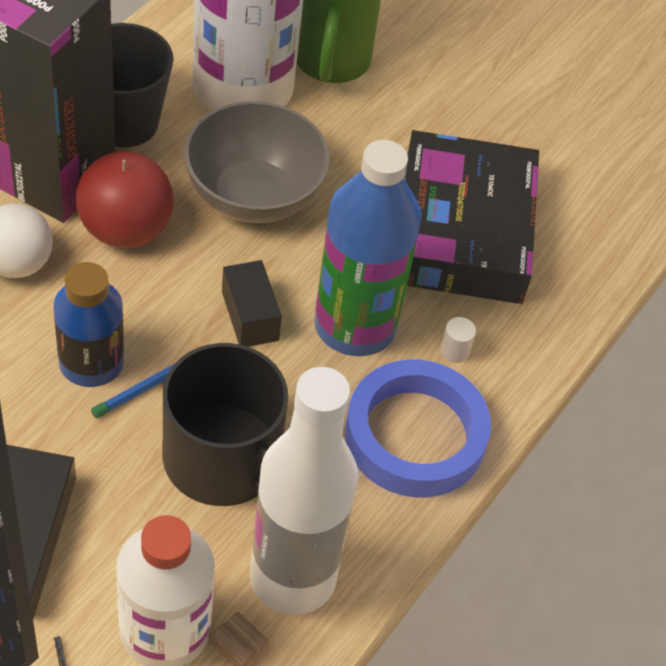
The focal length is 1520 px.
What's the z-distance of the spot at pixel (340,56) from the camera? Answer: Approx. 1.3 m
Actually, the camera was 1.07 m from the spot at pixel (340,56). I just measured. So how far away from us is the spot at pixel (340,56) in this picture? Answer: 1.07 m
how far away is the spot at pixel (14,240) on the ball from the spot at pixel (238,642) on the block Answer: Approx. 0.29 m
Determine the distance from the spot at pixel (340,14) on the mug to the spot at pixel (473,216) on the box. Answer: Approx. 0.17 m
